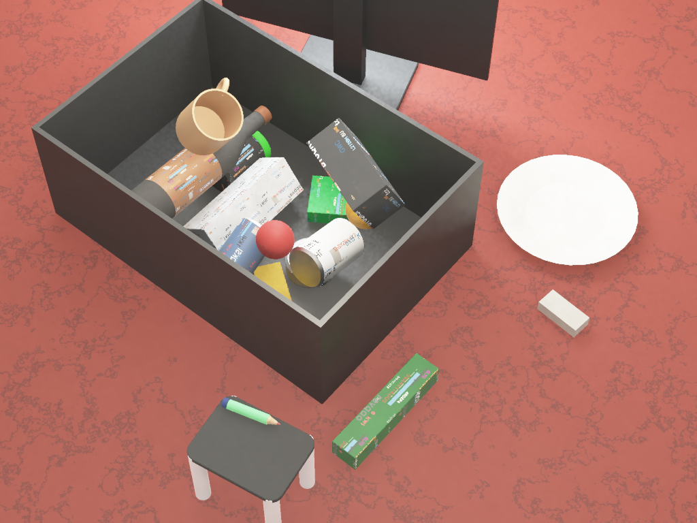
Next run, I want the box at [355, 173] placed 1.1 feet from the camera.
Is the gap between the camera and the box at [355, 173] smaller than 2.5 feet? No.
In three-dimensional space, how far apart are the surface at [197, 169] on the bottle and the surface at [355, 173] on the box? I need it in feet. 0.9 feet.
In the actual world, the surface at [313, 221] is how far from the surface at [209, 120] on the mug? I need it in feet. 0.8 feet.
